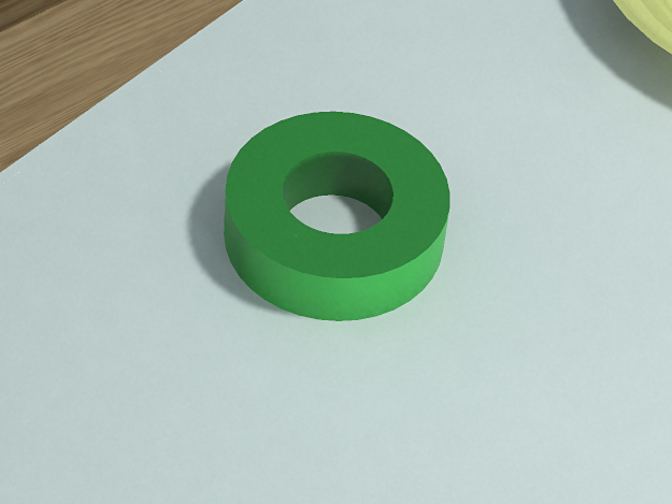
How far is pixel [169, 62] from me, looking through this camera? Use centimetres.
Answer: 67.1 cm
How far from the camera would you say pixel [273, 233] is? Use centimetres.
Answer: 60.2 cm
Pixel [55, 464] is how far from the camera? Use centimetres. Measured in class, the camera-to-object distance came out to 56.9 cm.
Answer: 56.9 cm
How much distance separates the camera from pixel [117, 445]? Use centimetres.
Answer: 57.4 cm
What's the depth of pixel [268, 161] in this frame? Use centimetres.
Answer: 62 cm
